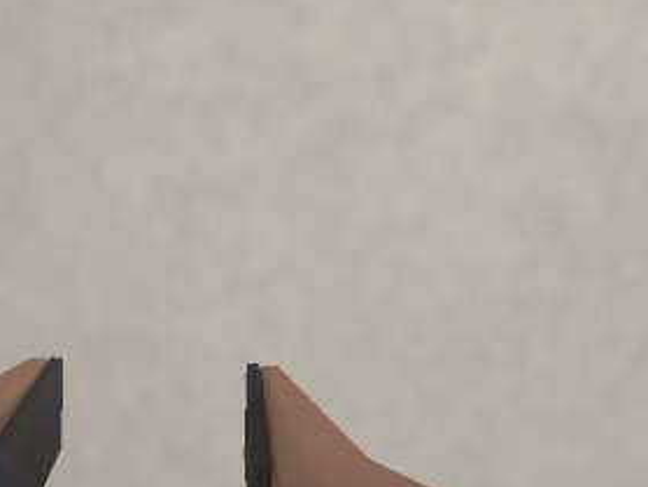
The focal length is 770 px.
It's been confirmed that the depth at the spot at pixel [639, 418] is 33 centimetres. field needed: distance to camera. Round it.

The depth of the spot at pixel [639, 418] is 33 centimetres.

